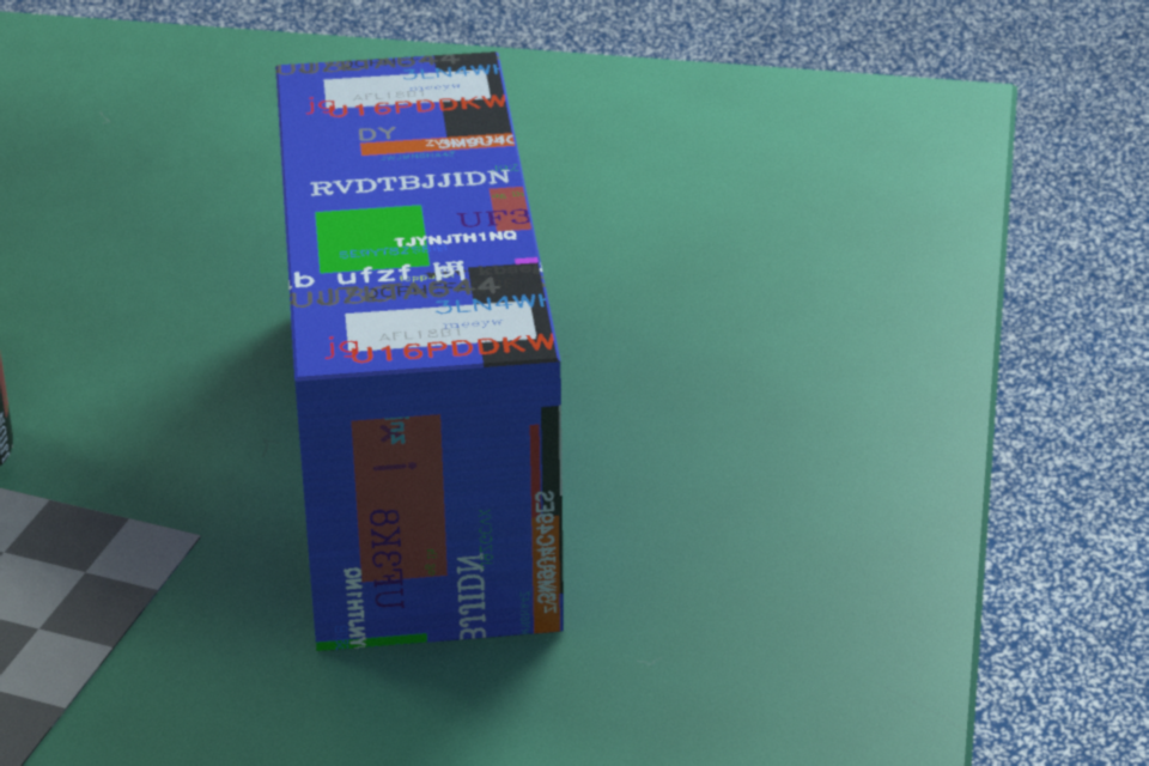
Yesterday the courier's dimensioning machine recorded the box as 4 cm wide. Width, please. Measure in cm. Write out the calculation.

Real size ≈ 4.0 cm (given)
Answer: 4.0 cm
